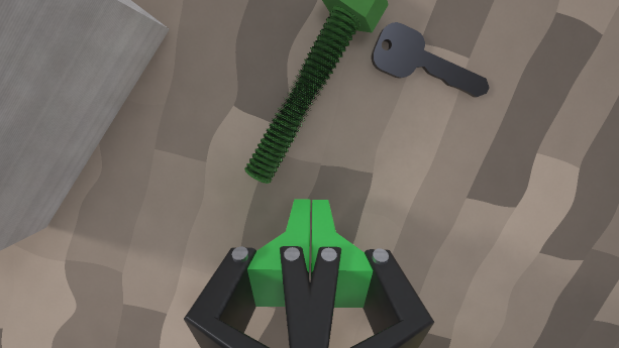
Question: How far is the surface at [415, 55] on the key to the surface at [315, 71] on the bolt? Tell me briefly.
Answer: About 4.1cm, straight-line.

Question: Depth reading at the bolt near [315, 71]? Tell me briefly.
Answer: It's about 10.7cm away.

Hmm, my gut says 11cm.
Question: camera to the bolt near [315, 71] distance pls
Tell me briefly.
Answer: It's about 10.7cm away.

